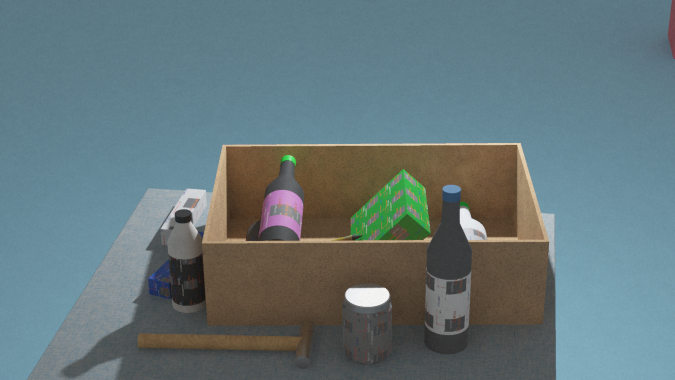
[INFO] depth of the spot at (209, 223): 2.2 meters
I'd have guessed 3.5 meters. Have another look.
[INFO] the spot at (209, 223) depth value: 2.2 meters
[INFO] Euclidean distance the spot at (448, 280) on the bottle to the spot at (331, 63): 3.2 meters
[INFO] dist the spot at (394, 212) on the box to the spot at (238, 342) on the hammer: 0.4 meters
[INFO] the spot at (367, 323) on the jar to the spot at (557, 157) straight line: 2.4 meters
